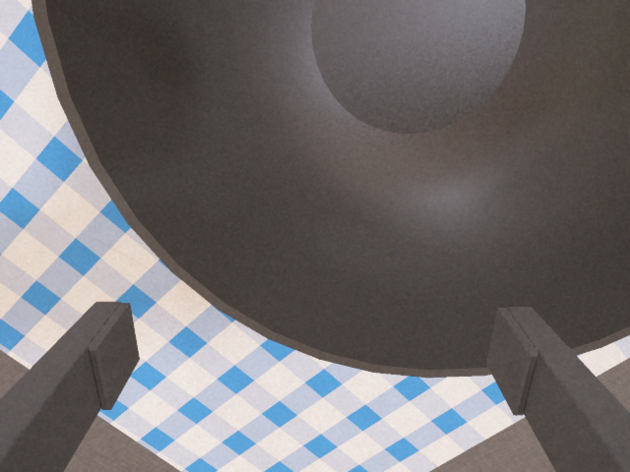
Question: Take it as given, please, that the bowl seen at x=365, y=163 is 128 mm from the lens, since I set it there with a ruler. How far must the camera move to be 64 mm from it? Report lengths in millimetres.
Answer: It works out to 64 mm.

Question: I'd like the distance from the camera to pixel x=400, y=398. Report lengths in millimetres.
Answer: That's 172 mm.

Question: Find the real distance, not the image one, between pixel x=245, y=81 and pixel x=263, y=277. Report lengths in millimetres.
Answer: 50 mm

